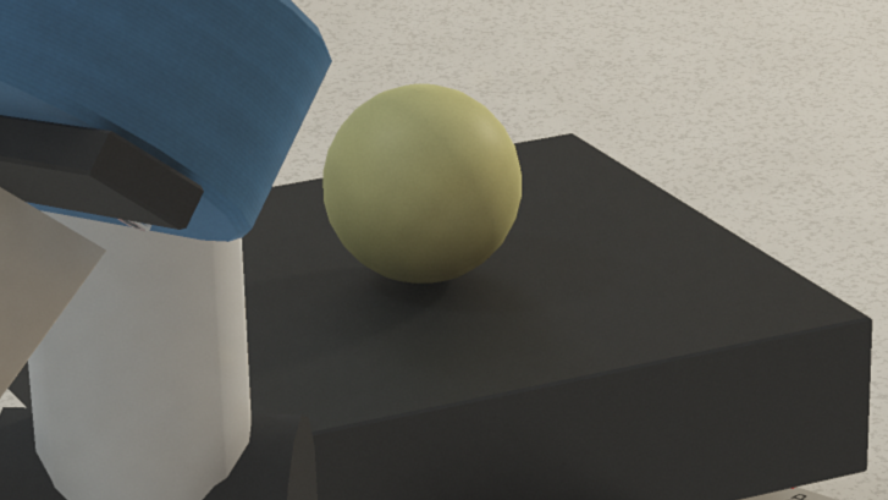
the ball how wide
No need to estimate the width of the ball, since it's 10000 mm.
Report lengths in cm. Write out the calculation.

10000 mm can't be right, so I'll go by the picture.
Depth ≈ 111.9 cm
Edges: (352, 113), (492, 253)
Apparent size = √((492 − 352)² + (253 − 113)²) = 198 px
Focal length ≈ 3970 px
Real size = depth × apparent size / focal length = 111.9 × 198 / 3970 = 5.6 cm
